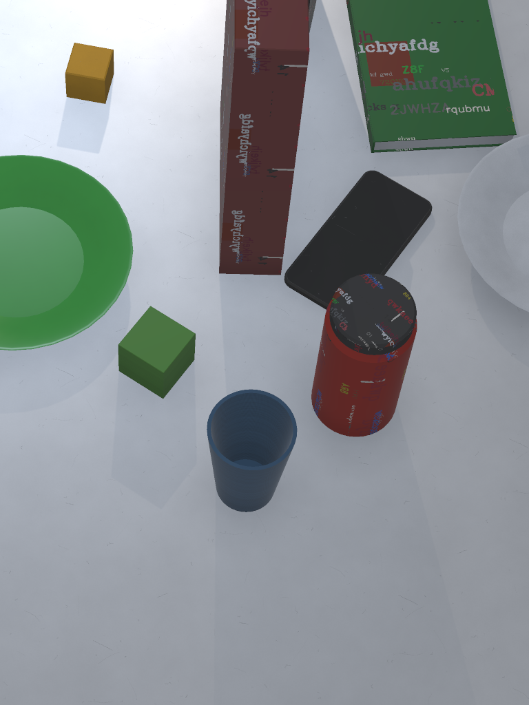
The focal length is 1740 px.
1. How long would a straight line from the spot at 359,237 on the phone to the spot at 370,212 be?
Close to 0.03 m.
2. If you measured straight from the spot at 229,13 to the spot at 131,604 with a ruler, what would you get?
Approximately 0.47 m.
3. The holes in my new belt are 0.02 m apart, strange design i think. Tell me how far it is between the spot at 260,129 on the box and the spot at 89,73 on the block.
About 0.29 m apart.
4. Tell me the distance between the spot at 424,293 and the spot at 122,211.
Just about 0.27 m.
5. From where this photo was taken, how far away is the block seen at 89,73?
About 1.54 m.
